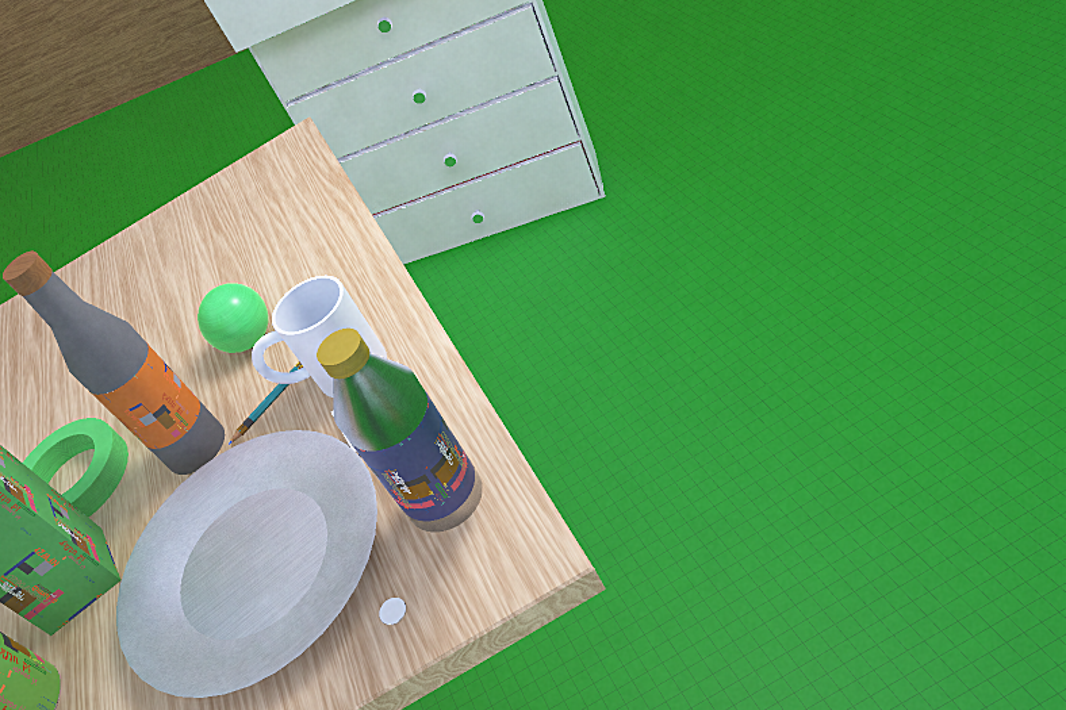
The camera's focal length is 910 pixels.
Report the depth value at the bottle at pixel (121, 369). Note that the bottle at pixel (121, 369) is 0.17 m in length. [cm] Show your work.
Real size ≈ 17.0 cm (given)
Opposite edges: (13, 261), (211, 459)
Size in pixels = √((211 − 13)² + (459 − 261)²) = 280 px
Distance = focal length × real size ÷ size in pixels = 910 × 17.0 ÷ 280 = 55.2 cm
